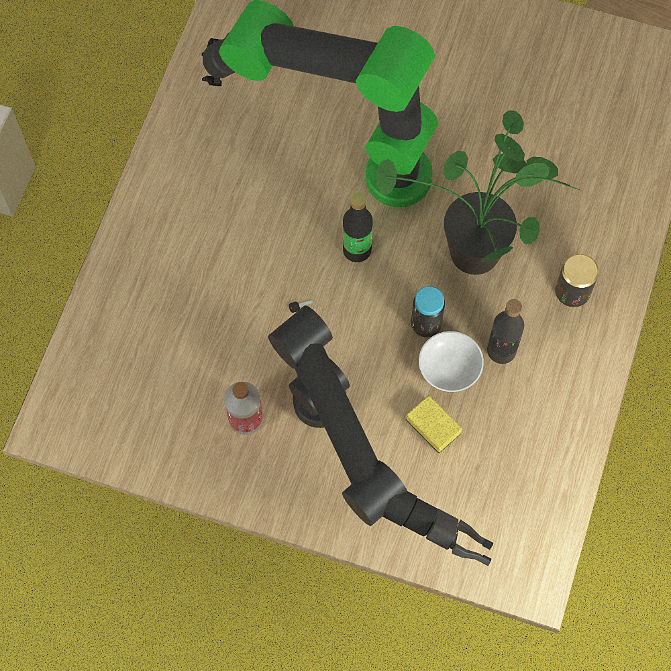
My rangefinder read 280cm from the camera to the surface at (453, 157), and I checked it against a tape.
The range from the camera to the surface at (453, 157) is 280cm.
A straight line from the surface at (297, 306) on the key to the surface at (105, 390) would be 43cm long.
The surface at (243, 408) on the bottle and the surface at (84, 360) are 39cm apart.
